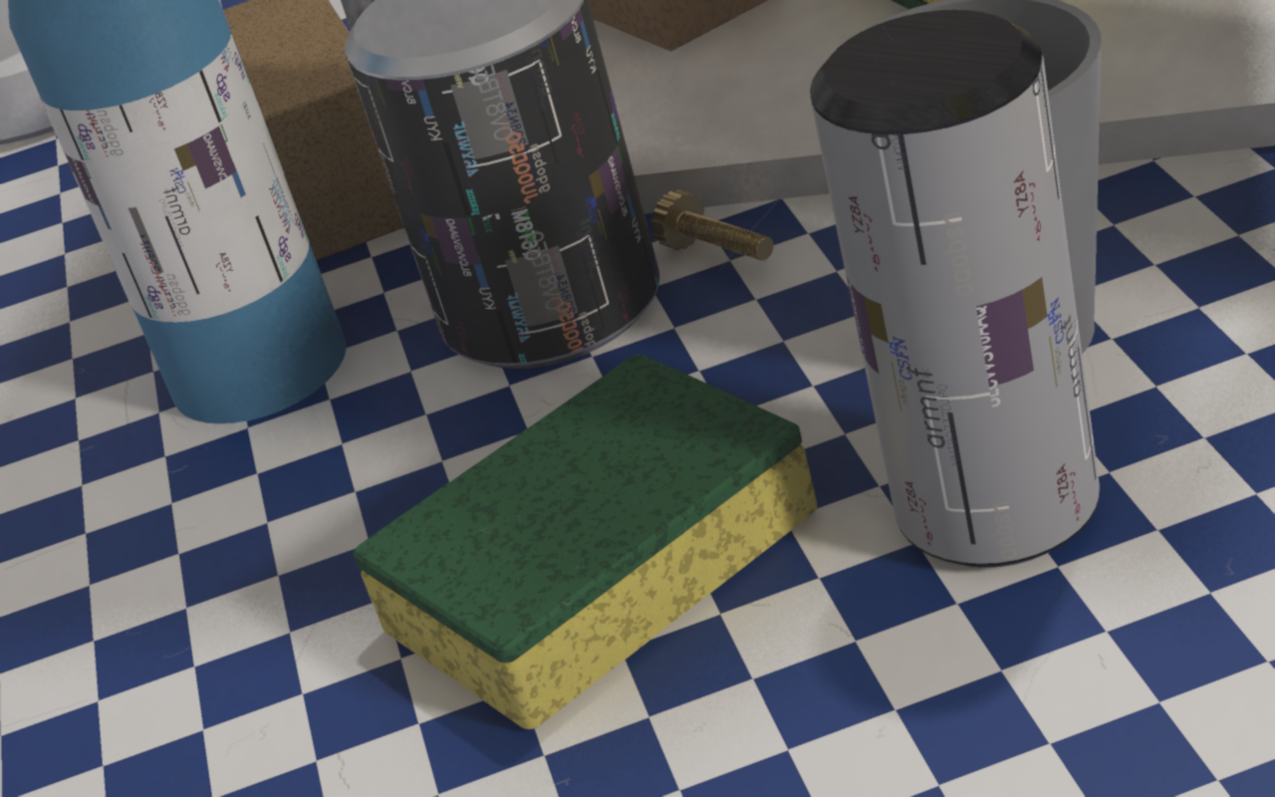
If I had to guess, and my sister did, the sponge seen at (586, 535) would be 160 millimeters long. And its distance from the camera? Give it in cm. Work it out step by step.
True size ≈ 11.0 cm
Edge pixels: (421, 657), (748, 402)
Apparent size = √((748 − 421)² + (657 − 402)²) = 415 px
Focal length ≈ 2090 px
Depth = focal length × true size ÷ apparent size = 2090 × 11.0 ÷ 415 = 55.4 cm
